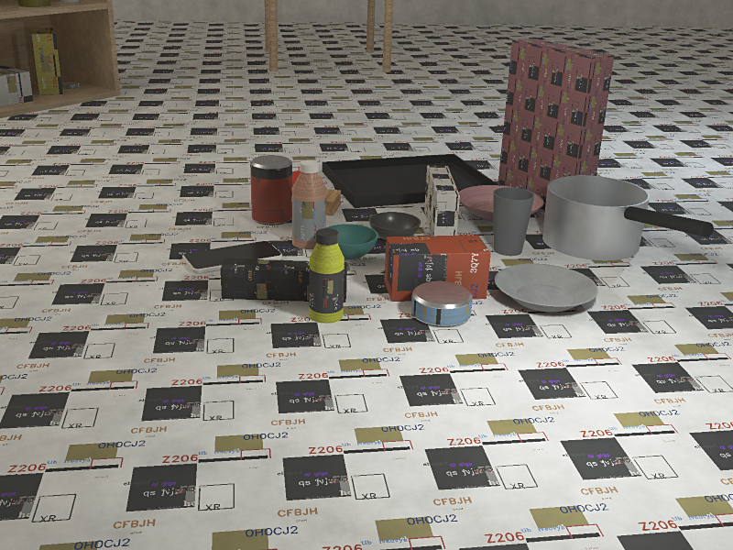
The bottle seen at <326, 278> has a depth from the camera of 114cm.
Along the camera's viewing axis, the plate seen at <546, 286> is 129cm out.
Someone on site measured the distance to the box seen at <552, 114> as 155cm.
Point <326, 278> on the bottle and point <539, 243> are 48cm apart.
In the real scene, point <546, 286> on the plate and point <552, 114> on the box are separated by 41cm, point to point.
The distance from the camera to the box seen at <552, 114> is 155cm.
